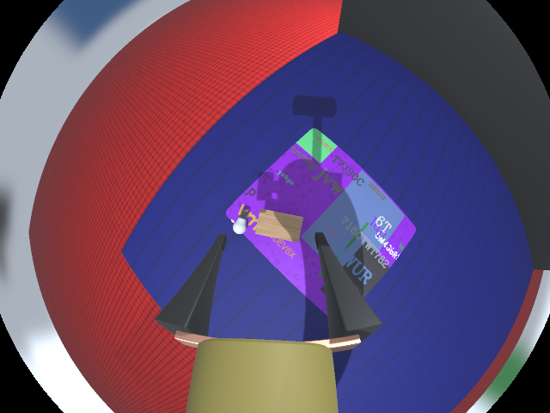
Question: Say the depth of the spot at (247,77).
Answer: About 113.4 cm.

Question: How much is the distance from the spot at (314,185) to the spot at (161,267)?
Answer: About 34.2 cm.

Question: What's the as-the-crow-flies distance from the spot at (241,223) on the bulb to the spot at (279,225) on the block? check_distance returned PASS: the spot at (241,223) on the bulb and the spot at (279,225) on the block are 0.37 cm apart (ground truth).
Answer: That 0.37 cm doesn't fit this picture. I'd estimate 6.6 cm.

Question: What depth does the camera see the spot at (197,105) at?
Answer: About 113.5 cm.

